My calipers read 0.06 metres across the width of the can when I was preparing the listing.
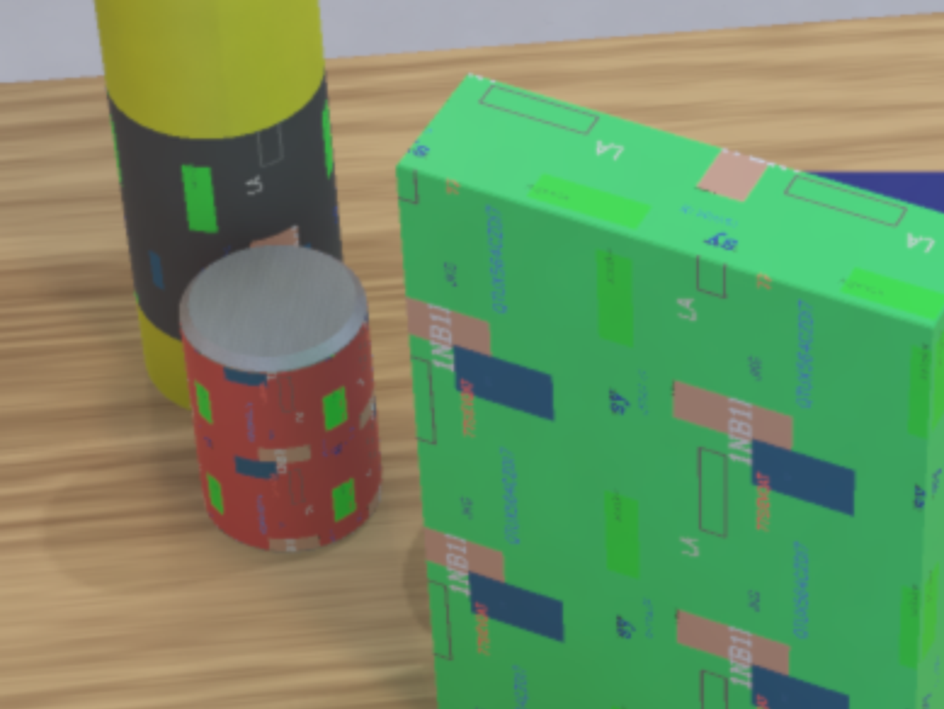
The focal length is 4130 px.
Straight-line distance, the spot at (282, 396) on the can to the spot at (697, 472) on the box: 0.2 metres.
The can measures 0.06 metres across.
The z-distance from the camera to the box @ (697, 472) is 1.22 metres.
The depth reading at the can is 1.36 metres.
